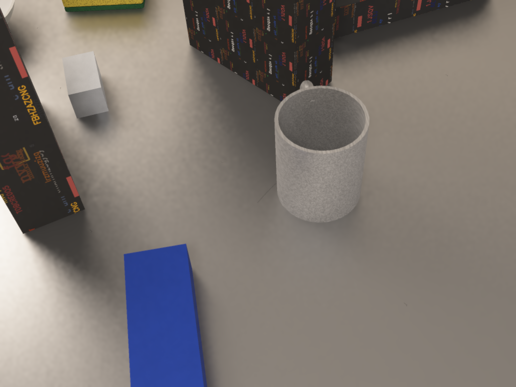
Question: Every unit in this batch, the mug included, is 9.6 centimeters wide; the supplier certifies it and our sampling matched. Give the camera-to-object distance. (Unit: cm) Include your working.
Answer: Physical size = 9.6 cm (your figure)
Edges: (276, 146), (364, 157)
Size in the image = sqrt((364 - 276)**2 + (157 - 146)**2) = 89 px
Focal length ~ 650 px
Distance = focal length * physical size / size in the image = 650 * 9.6 / 89 = 70.1 cm
